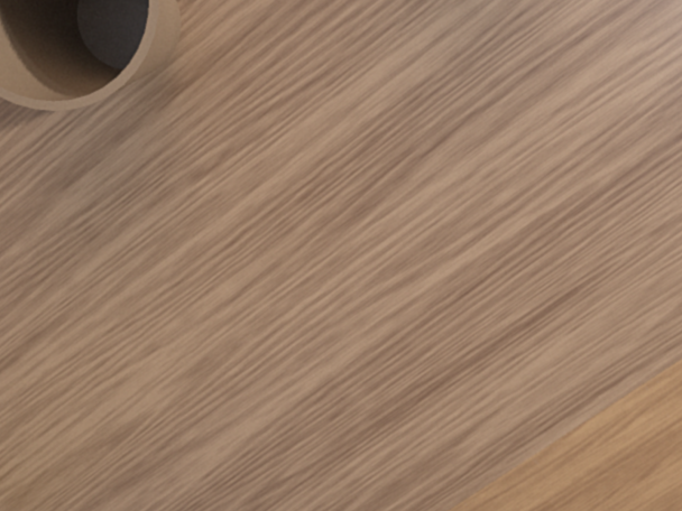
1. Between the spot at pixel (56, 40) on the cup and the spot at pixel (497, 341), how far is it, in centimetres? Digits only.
26
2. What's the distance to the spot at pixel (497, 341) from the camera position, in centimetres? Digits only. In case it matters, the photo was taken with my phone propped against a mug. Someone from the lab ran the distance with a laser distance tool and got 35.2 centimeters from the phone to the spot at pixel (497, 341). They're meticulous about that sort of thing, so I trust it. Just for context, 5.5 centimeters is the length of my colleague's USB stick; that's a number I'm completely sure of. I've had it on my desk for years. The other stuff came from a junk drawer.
35.2
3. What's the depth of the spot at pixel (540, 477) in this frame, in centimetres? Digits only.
149.8
